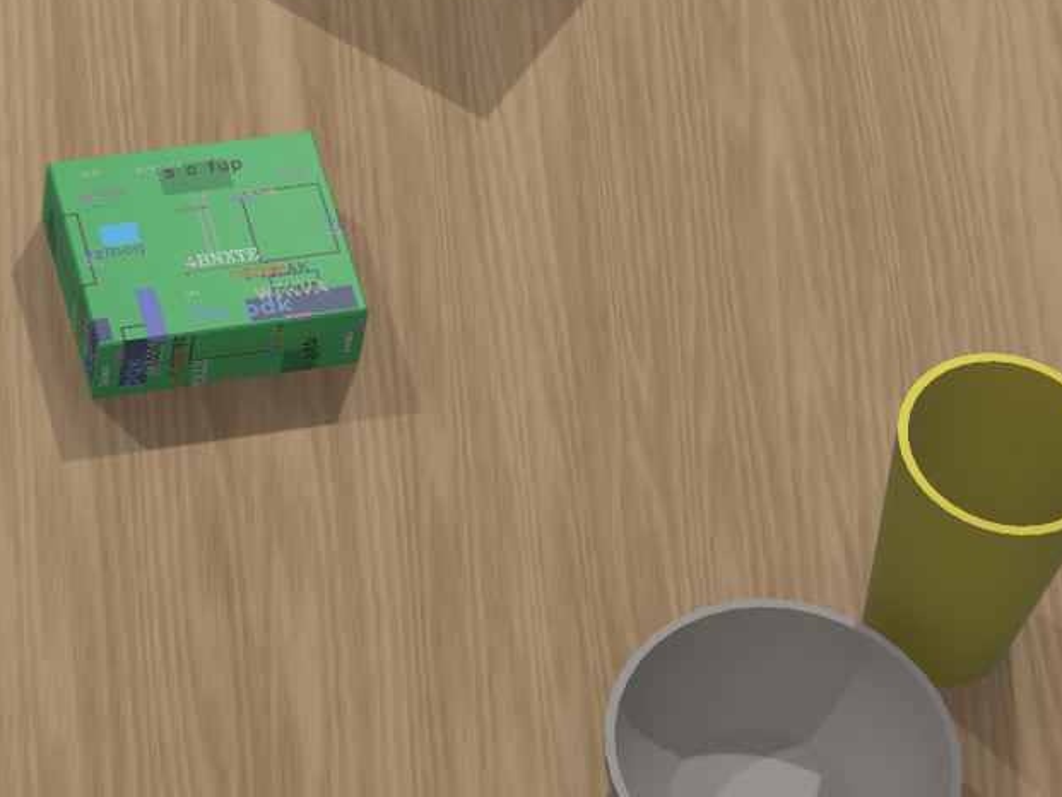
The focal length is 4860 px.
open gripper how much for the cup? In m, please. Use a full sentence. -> The physical width of the cup comes out to 0.06 m.
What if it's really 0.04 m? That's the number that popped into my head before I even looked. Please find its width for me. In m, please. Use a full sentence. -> The physical width of the cup comes out to 0.06 m.
